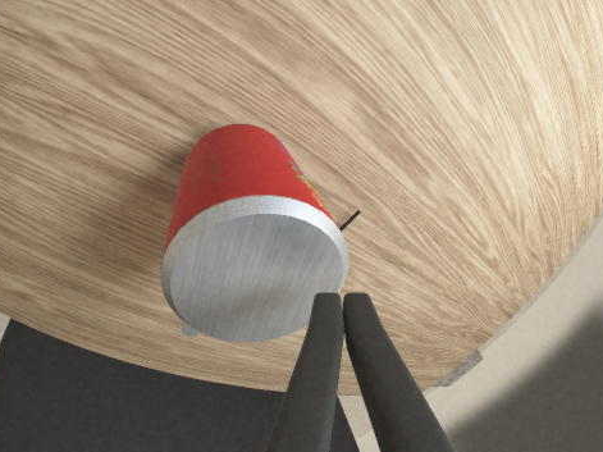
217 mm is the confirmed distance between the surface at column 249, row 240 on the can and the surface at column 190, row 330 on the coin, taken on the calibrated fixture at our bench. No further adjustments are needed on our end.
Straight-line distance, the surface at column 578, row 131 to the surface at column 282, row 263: 437 mm.
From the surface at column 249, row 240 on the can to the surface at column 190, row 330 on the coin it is 217 mm.
